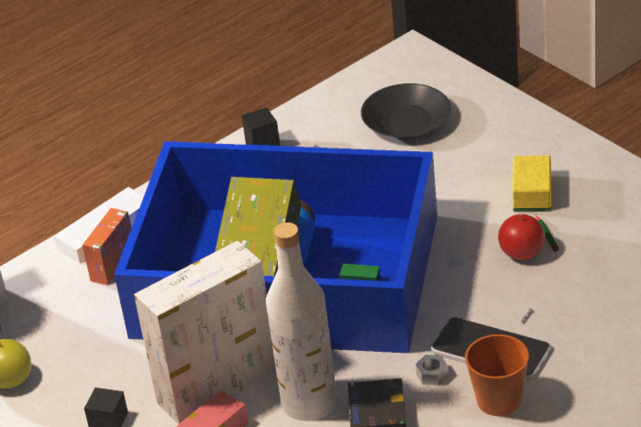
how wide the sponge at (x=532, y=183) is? 0.06 m or so.
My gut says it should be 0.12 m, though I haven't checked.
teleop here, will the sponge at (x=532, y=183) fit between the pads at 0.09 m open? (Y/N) Y
